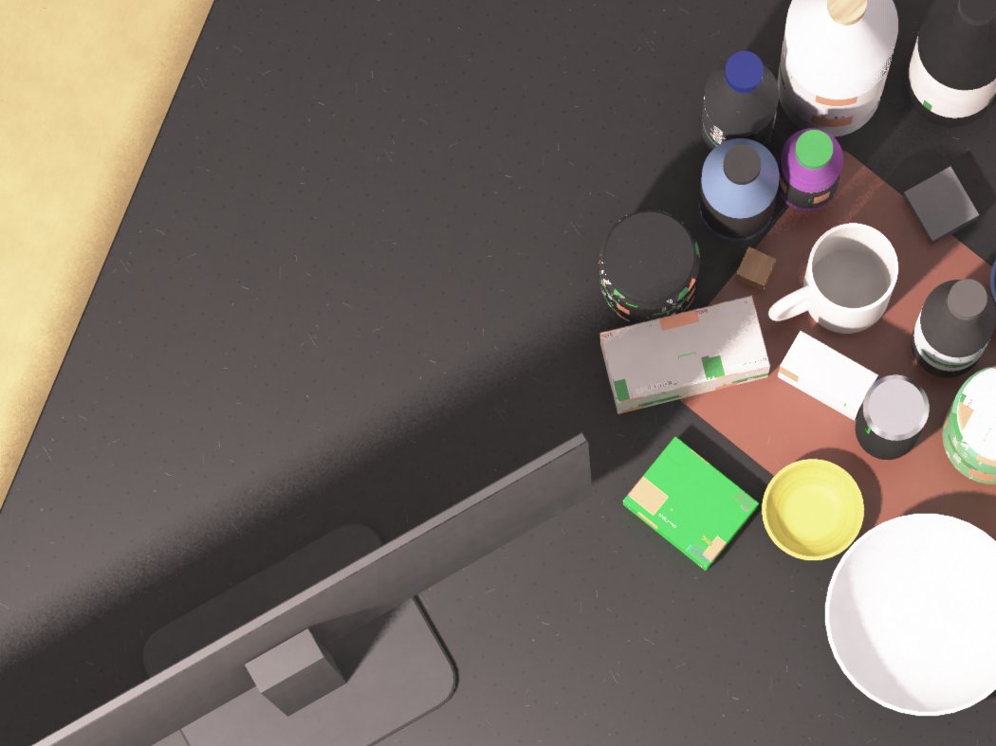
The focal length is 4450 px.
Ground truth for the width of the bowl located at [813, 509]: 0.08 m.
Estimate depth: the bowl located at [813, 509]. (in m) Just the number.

3.56

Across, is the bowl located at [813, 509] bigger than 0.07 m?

Yes

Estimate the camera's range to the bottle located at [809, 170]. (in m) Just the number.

3.47

